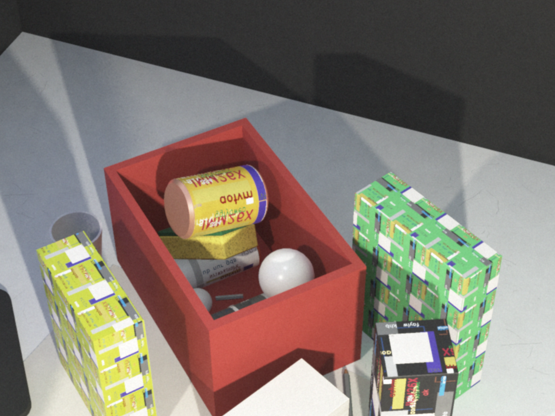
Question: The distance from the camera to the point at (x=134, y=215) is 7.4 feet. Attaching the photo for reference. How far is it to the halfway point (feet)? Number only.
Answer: 3.7

